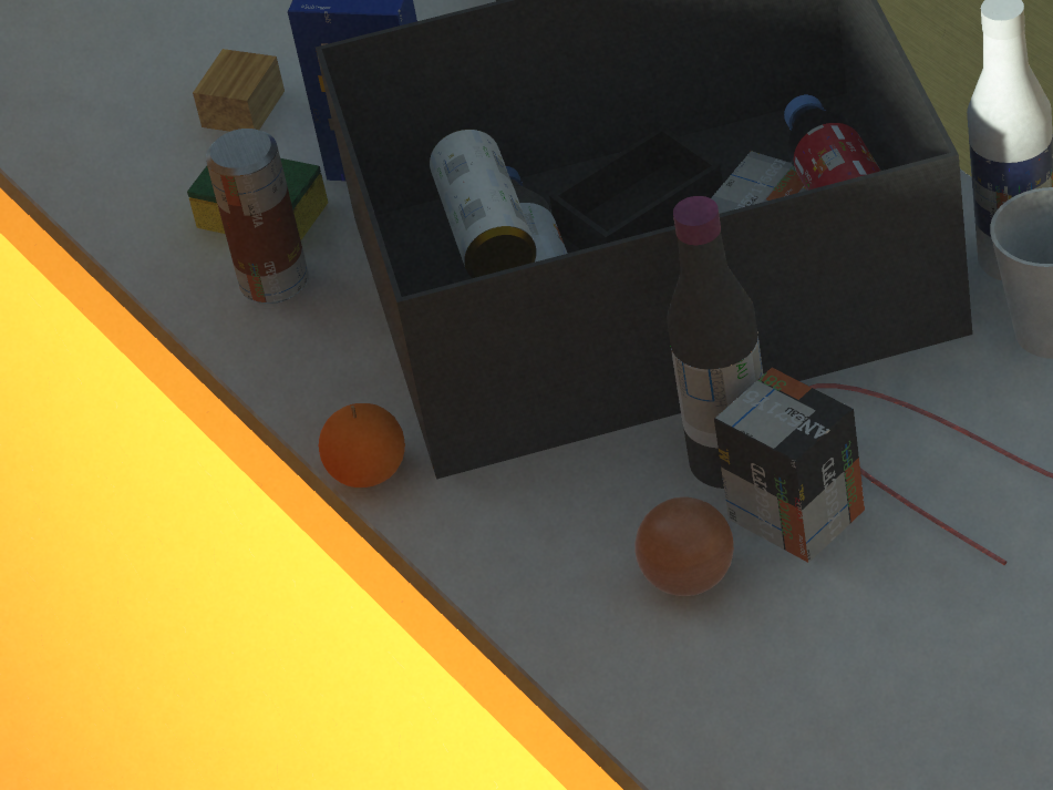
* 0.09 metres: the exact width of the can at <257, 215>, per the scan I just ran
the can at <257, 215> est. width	0.09 metres.
